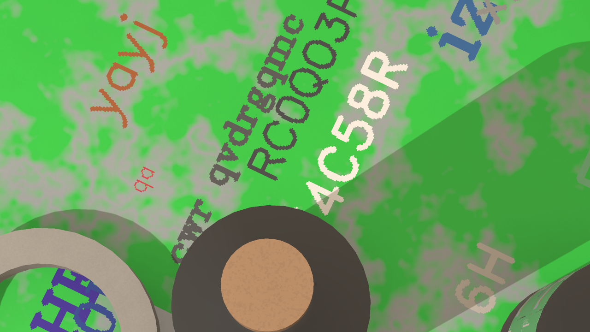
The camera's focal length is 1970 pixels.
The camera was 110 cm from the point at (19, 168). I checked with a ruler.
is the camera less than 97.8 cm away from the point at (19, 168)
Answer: no
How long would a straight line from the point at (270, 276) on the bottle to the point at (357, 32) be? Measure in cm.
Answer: 38.8
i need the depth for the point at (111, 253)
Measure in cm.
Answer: 106.6
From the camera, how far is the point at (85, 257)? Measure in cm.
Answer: 106.6
